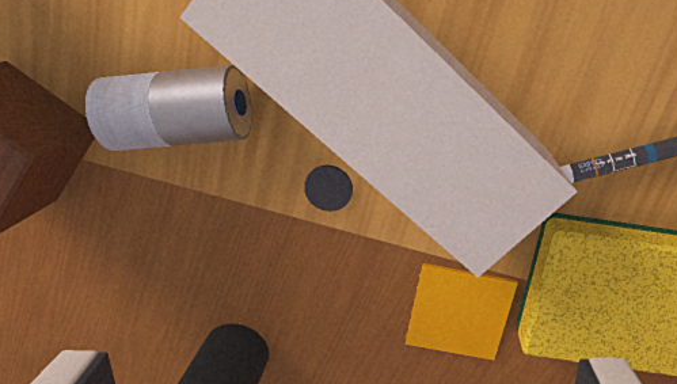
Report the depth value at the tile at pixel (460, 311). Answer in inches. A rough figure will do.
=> 11 in
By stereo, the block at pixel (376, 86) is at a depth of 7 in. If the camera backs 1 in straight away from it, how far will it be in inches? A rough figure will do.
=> 8 in
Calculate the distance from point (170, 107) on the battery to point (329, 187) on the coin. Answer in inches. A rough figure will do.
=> 3 in
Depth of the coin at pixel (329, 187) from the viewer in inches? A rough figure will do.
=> 10 in
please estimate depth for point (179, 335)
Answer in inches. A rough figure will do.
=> 12 in
